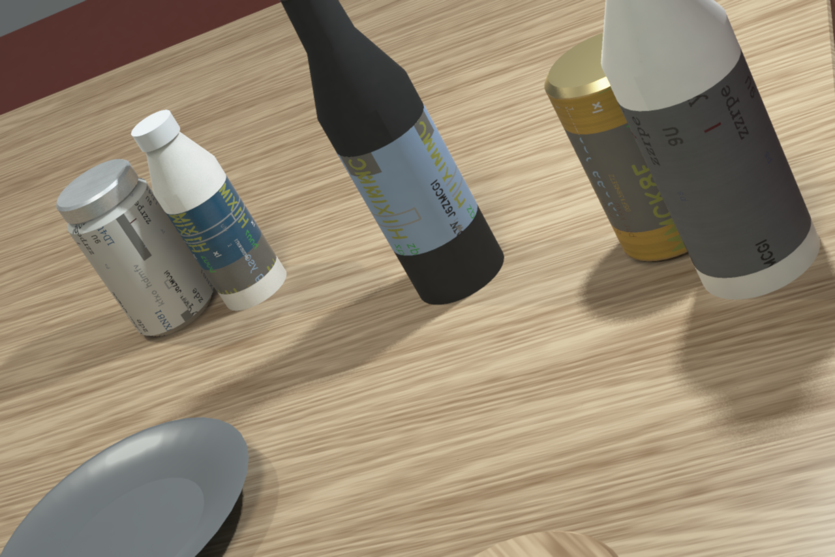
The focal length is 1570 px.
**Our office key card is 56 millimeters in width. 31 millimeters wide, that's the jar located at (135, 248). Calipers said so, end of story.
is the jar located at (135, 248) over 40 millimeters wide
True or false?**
false

